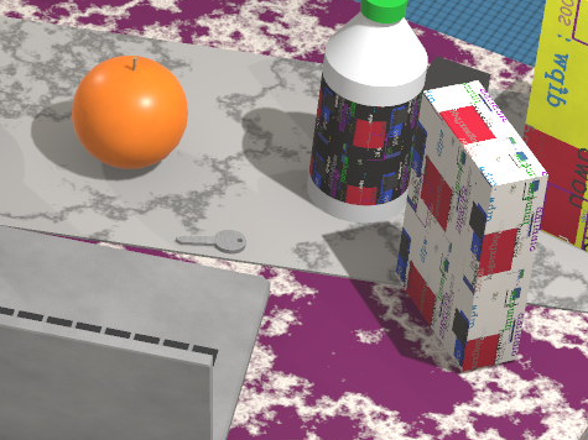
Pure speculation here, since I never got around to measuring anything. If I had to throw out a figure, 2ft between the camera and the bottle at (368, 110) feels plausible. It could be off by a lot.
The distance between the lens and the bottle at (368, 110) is 10ft.
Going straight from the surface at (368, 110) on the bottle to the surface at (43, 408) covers 1ft.
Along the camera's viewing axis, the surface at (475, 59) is 11ft out.
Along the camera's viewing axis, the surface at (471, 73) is 11ft out.
